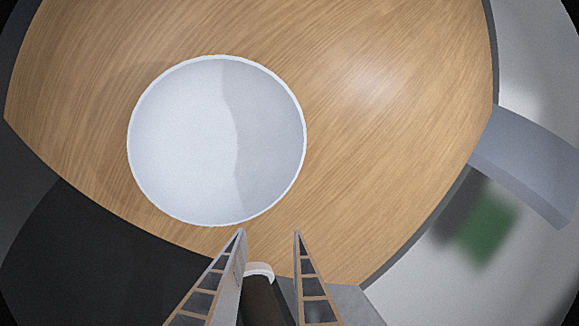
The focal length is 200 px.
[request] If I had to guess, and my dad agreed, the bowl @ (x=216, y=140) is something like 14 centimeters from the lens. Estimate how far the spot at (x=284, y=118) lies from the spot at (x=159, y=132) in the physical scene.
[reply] Approximately 12.2 centimeters.
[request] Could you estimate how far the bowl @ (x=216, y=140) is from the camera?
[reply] Approximately 19.1 centimeters.
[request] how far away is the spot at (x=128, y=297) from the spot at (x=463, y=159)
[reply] Approximately 113.3 centimeters.
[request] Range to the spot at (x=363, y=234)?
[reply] Approximately 40.8 centimeters.
